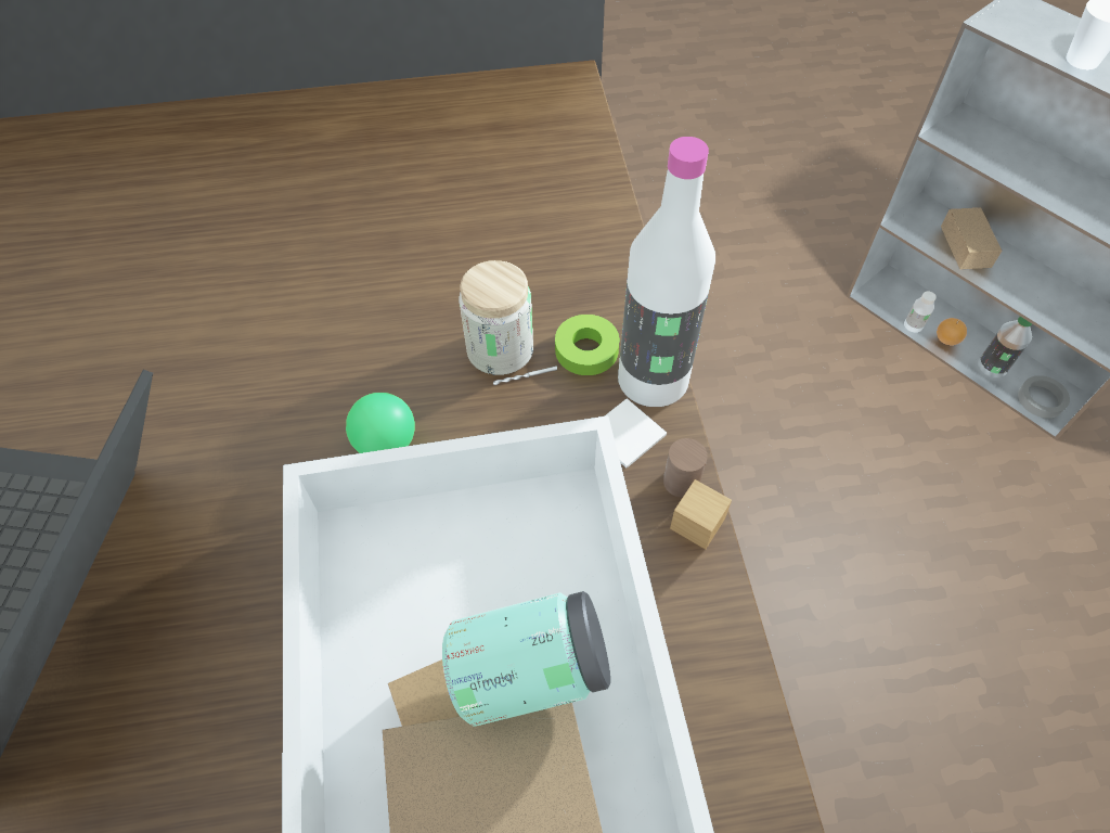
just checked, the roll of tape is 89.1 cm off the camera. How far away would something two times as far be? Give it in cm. 178.2 cm
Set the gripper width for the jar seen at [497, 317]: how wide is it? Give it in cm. 6.9 cm
